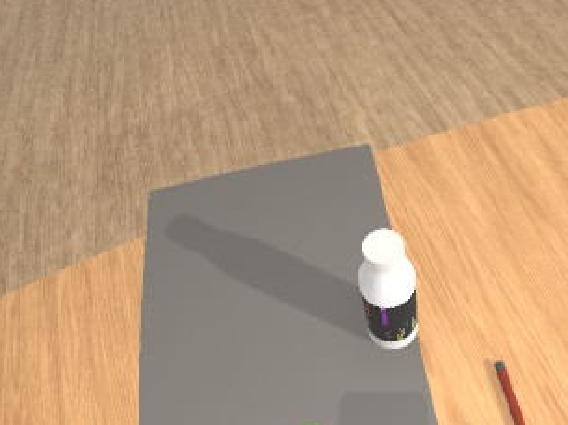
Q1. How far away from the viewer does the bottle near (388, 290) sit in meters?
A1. I'd say 0.413 m.

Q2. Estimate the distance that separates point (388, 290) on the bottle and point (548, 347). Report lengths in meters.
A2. About 0.166 m.

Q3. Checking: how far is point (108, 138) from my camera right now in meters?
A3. 2.273 m, roughly.

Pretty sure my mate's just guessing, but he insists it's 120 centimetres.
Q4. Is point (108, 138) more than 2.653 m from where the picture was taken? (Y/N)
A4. N

